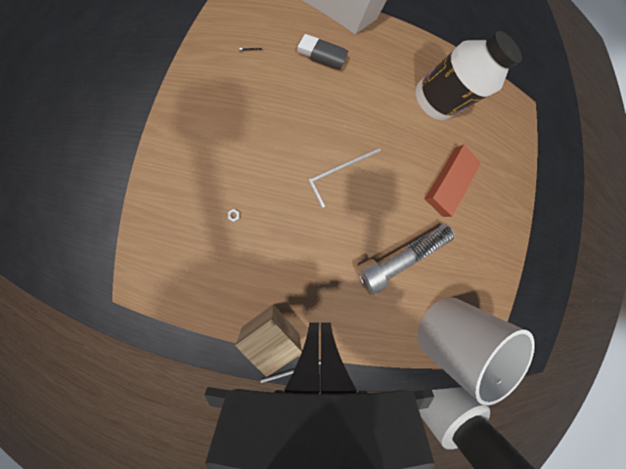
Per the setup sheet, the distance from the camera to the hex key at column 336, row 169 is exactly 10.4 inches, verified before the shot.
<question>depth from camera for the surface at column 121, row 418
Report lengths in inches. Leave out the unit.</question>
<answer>45.1</answer>
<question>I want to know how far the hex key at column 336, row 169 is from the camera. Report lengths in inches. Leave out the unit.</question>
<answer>10.4</answer>
